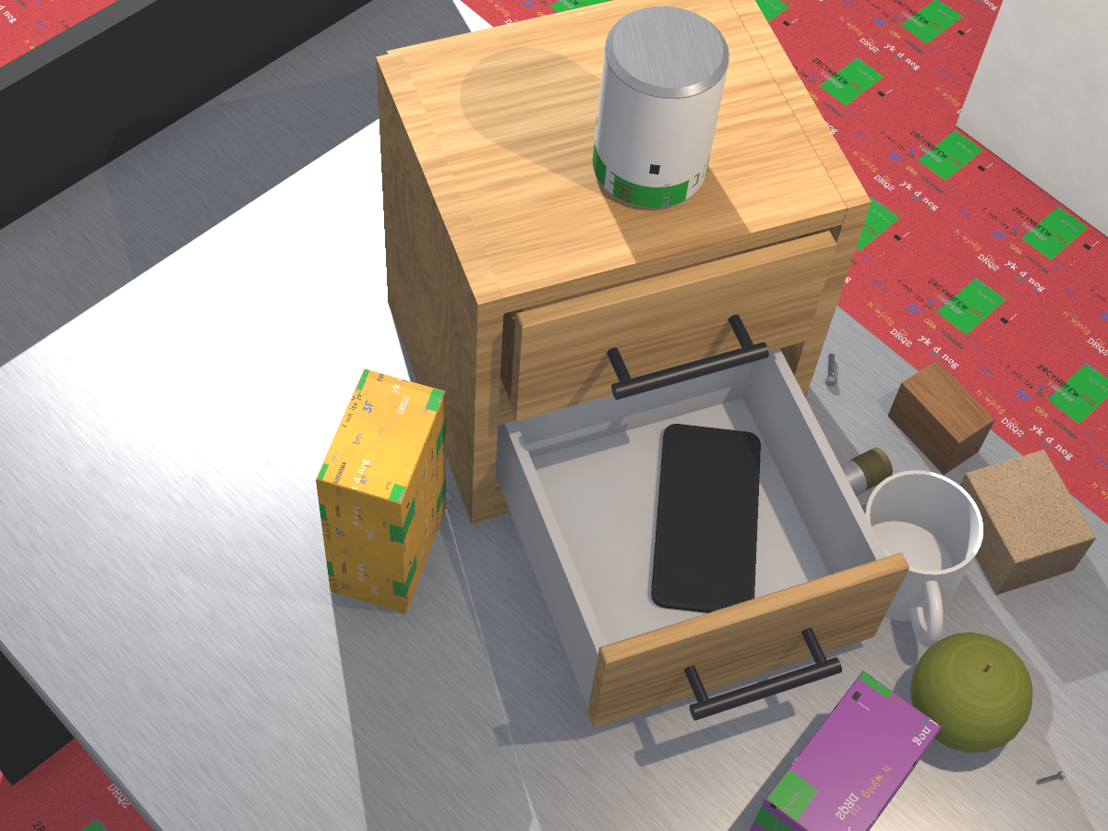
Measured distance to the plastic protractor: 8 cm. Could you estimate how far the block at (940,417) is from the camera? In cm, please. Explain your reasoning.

Actual size ≈ 8.0 cm
Opposite edges: (905, 380), (975, 453)
Apparent size = √((975 - 905)² + (453 - 380)²) = 101 px
Focal length ≈ 1690 px
Distance from the camera = focal length × actual size / apparent size = 1690 × 8.0 / 101 = 133.9 cm
